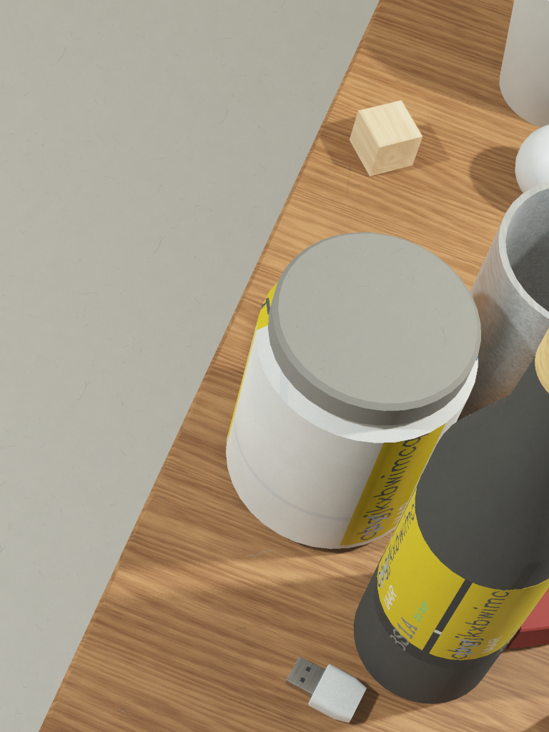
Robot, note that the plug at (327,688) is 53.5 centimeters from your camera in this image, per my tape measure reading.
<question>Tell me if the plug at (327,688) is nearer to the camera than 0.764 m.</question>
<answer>yes</answer>
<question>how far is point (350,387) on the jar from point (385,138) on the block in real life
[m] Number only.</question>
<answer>0.187</answer>
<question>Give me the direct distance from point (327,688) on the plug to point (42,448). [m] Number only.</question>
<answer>0.648</answer>
